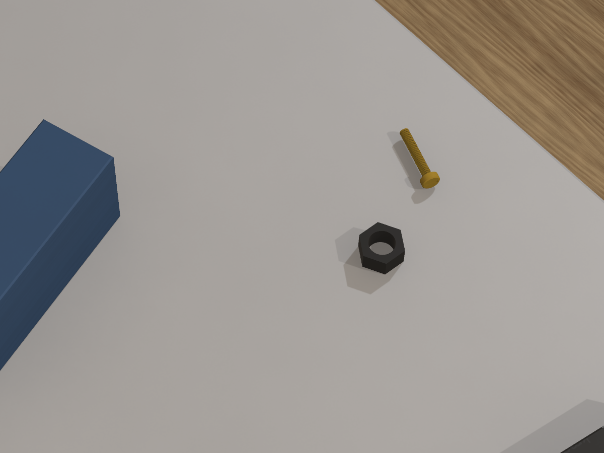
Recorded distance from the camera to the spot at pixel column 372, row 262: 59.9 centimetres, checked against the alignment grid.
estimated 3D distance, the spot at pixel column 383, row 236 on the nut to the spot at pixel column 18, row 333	11.4 centimetres.
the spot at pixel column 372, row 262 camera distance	59.9 centimetres.
